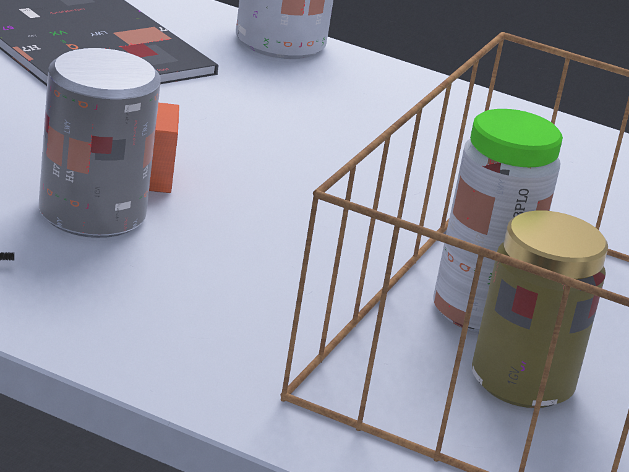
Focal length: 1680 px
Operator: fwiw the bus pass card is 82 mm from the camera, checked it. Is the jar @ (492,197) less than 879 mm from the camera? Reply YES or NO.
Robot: NO
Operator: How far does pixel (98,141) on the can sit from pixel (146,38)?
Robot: I'd say 346 mm.
